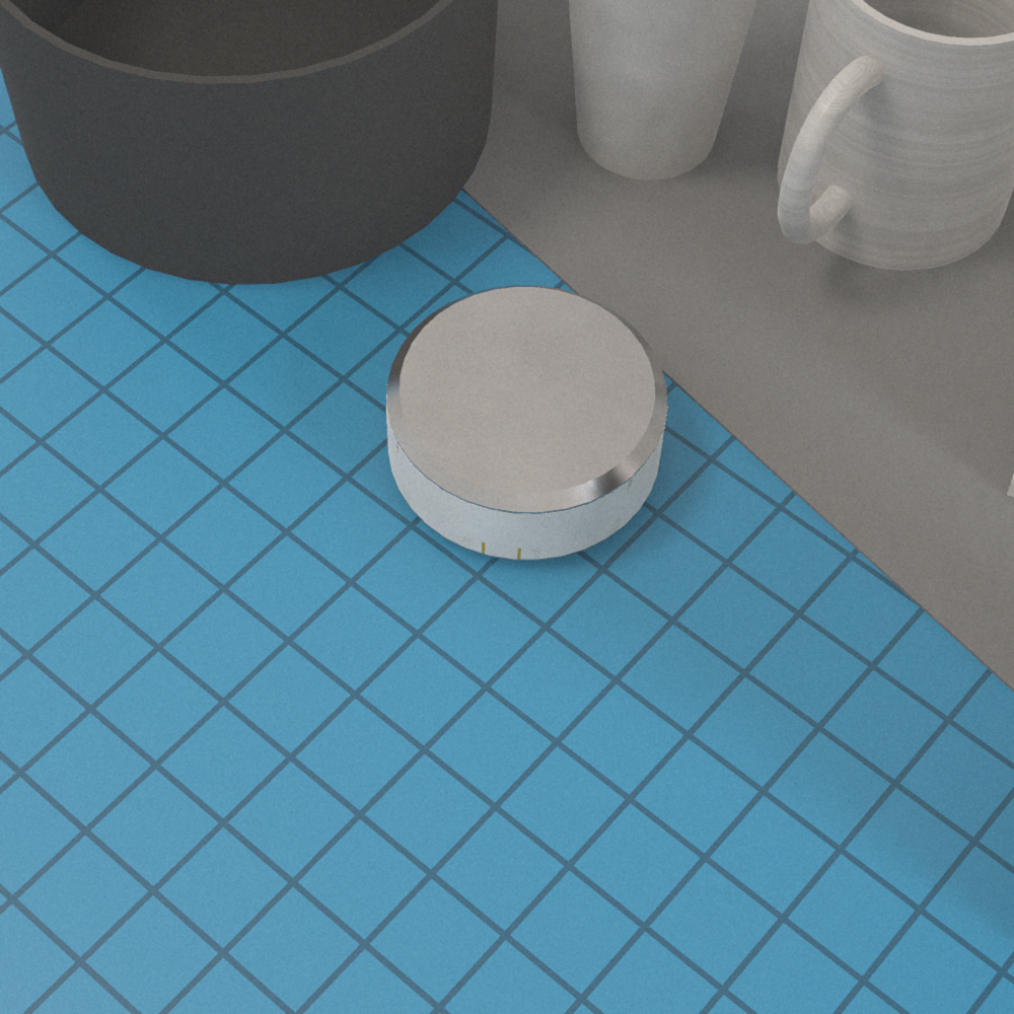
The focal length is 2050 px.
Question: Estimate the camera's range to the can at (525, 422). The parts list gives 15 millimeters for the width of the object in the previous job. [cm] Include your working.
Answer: Actual span ≈ 8.3 cm
Edge pixels: (387, 422), (664, 422)
Apparent span = 664 - 387 = 277 px
Distance = focal length × actual span / apparent span = 2050 × 8.3 / 277 = 61.4 cm
